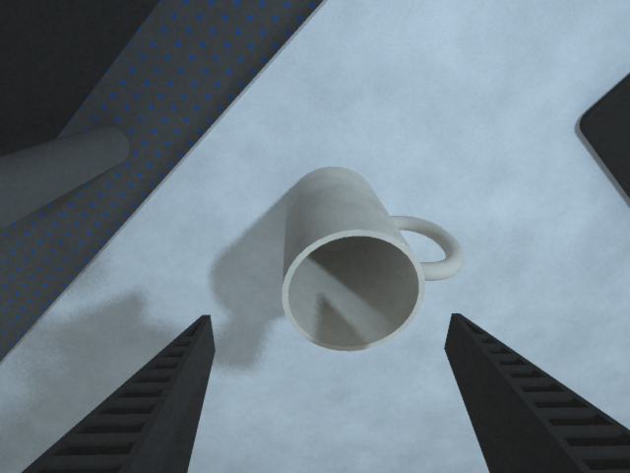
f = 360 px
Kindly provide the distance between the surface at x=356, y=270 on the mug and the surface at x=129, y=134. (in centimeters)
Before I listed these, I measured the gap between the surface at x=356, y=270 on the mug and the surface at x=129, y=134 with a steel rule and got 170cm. 170
